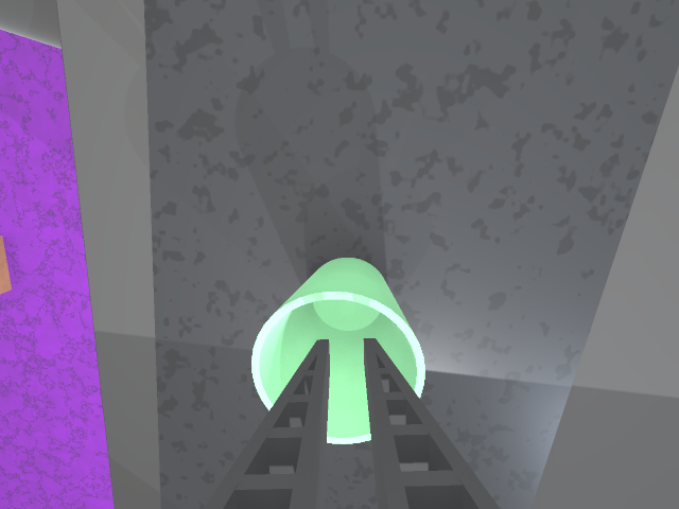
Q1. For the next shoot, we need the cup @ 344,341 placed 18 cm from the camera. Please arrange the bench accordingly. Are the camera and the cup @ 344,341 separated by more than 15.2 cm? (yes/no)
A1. Yes

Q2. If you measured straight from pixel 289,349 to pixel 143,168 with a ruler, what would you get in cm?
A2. 12.7 cm

